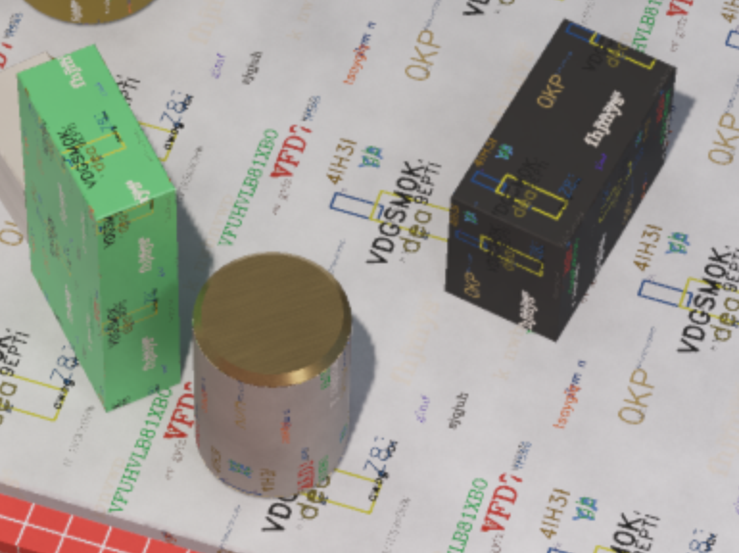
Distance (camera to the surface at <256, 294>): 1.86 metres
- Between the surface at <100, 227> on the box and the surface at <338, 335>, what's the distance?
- ~0.11 metres
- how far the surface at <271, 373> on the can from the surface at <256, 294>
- ~0.04 metres
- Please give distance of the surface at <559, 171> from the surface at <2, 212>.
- ~0.25 metres
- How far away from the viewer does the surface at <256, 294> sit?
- 1.86 metres
